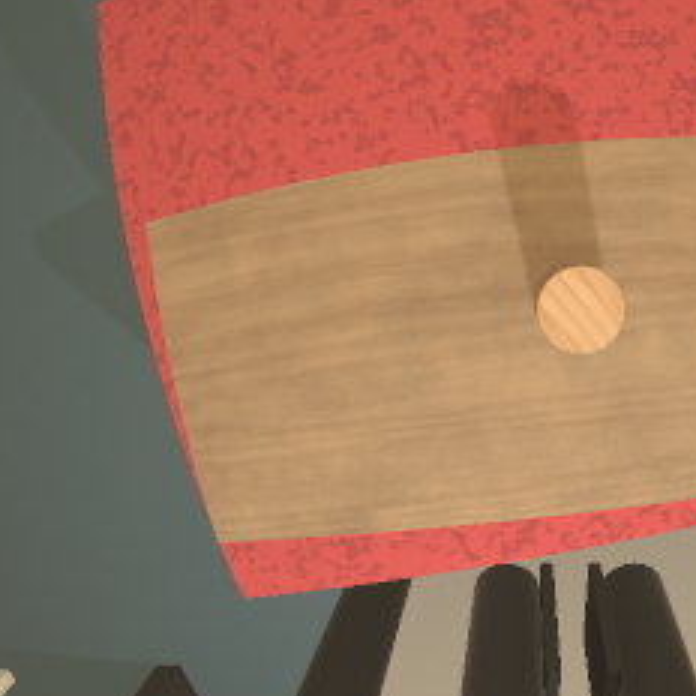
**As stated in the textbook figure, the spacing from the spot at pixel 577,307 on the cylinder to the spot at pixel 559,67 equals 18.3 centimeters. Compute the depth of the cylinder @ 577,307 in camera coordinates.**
32.4 centimeters

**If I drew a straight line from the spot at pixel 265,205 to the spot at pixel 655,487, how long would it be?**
36.8 centimeters

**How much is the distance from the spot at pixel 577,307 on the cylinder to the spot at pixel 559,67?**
18.3 centimeters

